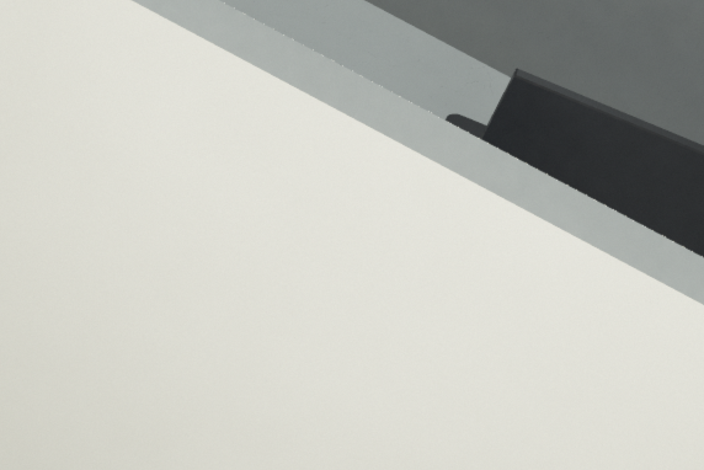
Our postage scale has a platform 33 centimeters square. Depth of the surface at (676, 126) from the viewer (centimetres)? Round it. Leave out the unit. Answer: 175
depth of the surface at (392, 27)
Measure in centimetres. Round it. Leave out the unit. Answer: 164
